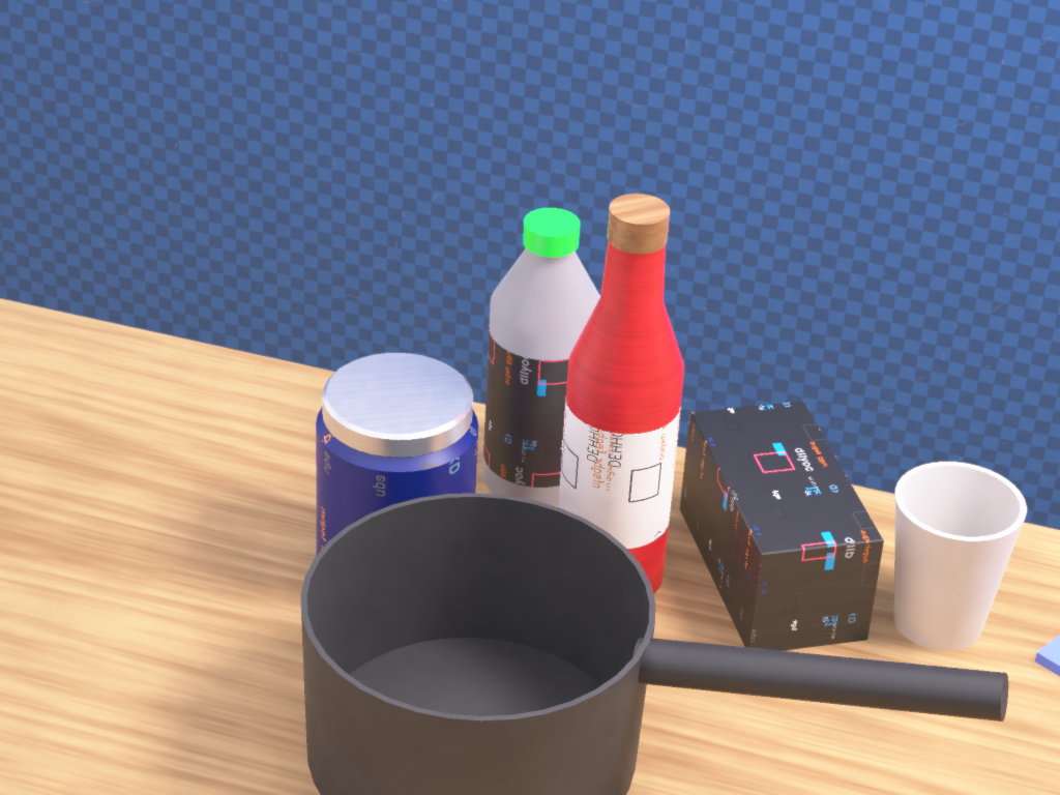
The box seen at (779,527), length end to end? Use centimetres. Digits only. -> 15
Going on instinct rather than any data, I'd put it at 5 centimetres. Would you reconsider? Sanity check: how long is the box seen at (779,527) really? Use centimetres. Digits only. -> 15
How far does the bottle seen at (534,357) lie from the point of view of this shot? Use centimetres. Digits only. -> 132
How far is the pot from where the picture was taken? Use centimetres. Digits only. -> 127
